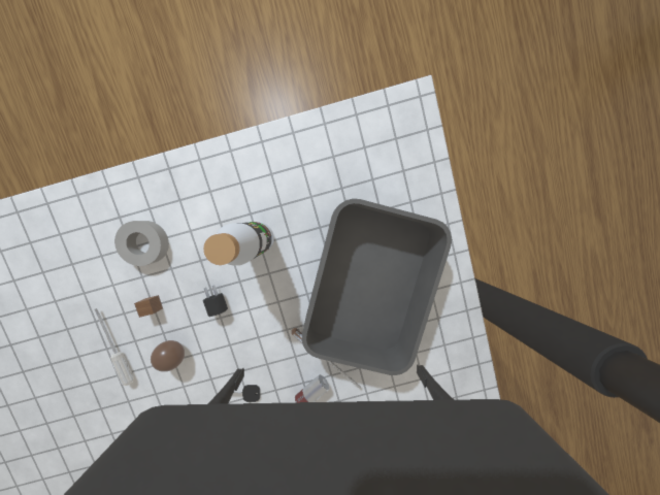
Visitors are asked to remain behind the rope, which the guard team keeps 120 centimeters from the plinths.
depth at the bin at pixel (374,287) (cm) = 38.8
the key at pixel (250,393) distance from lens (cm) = 40.6
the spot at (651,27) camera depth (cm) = 104.7
